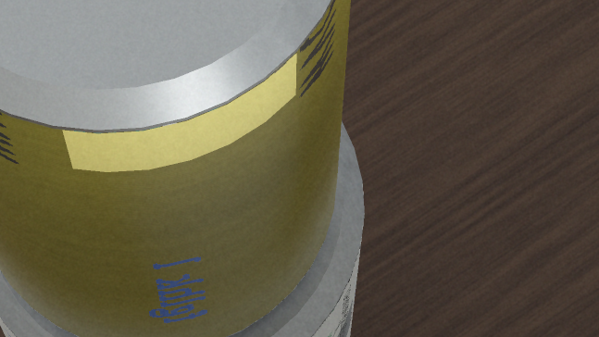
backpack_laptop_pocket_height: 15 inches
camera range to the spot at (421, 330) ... 25.7 inches
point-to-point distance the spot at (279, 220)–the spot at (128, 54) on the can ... 2.8 inches
